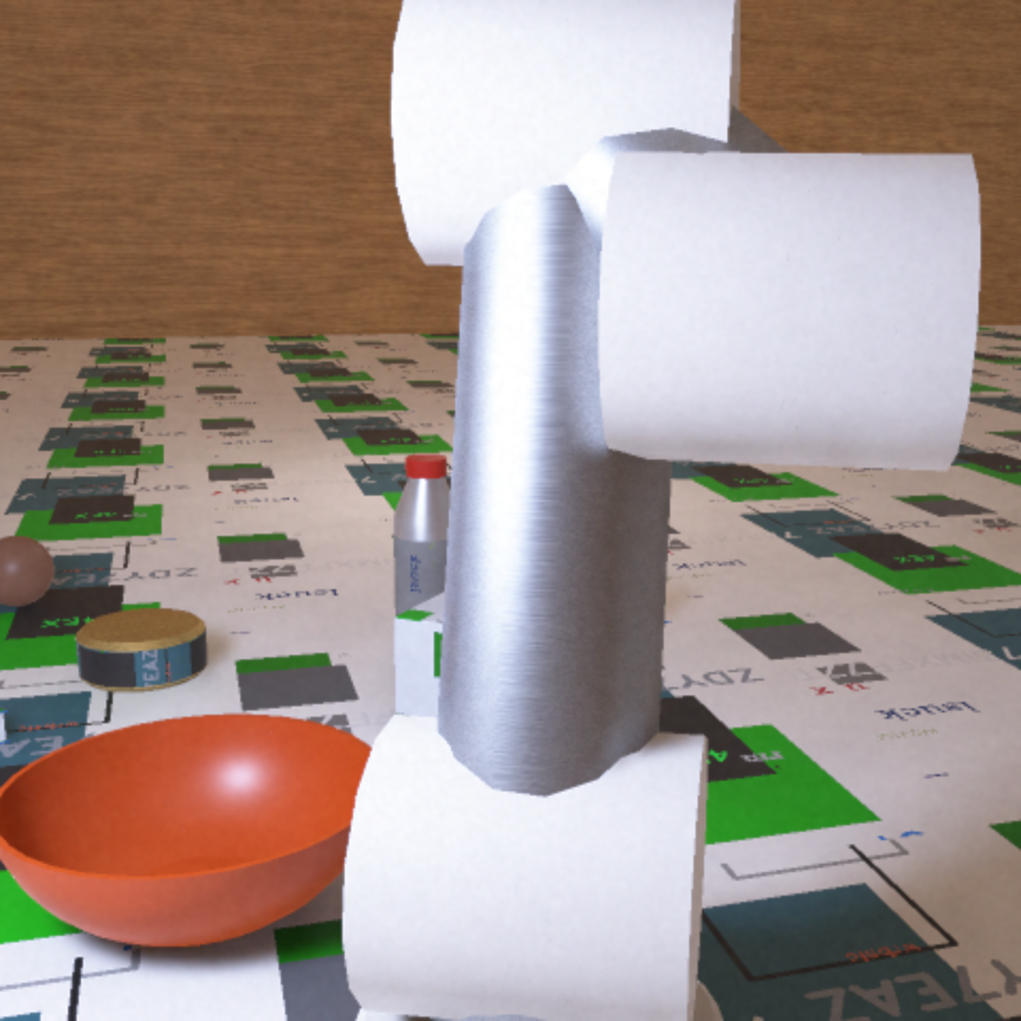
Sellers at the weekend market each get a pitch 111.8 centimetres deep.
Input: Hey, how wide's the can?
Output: about 8.3 centimetres
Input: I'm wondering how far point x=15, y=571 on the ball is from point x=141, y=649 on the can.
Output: about 22.9 centimetres
